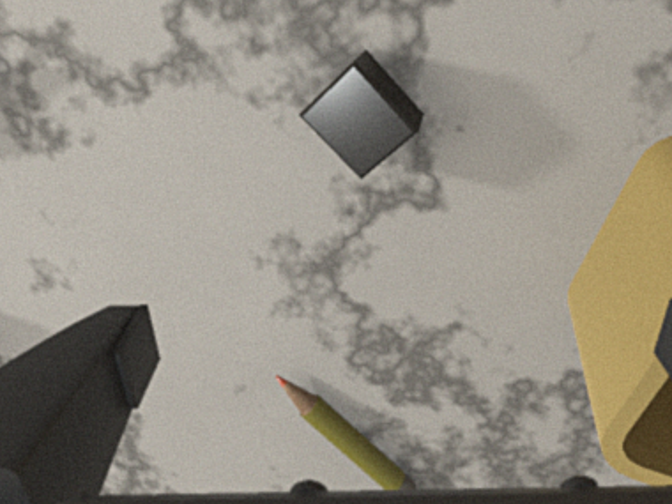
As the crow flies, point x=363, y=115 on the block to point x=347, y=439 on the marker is 0.177 m.
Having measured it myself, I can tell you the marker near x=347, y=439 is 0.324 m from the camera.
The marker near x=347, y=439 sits 0.324 m from the camera.
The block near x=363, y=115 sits 0.214 m from the camera.
